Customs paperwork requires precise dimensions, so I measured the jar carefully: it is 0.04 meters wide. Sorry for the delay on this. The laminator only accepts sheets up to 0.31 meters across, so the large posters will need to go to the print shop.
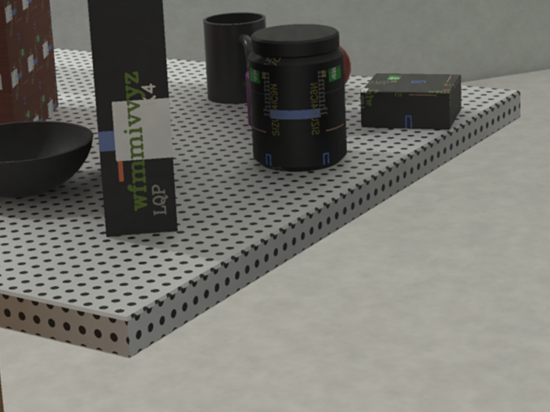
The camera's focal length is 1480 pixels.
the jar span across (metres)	0.04
